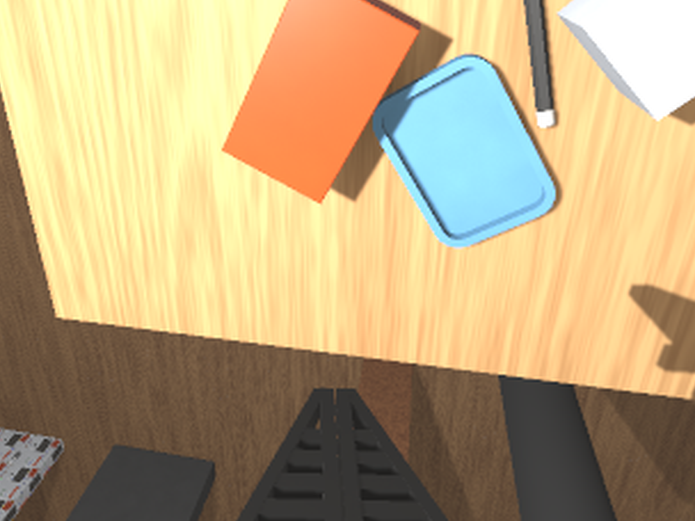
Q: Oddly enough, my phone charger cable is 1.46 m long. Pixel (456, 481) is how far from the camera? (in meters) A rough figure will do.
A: 1.75 m, roughly.
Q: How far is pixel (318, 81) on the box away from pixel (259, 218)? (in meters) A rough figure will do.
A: About 0.13 m, straight-line.
